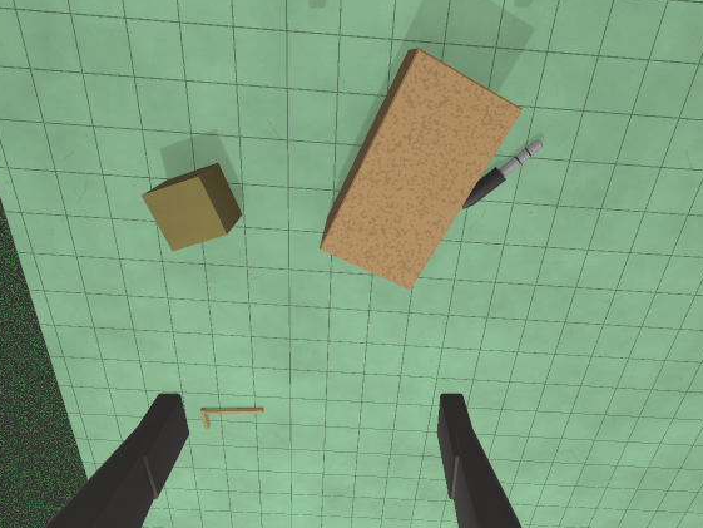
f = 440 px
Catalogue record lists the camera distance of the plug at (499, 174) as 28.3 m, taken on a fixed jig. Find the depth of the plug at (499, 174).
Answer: I think there's been a mix-up: it looks like 28.3 cm, not 28.3 m.
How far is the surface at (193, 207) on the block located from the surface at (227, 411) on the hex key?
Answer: 20 cm
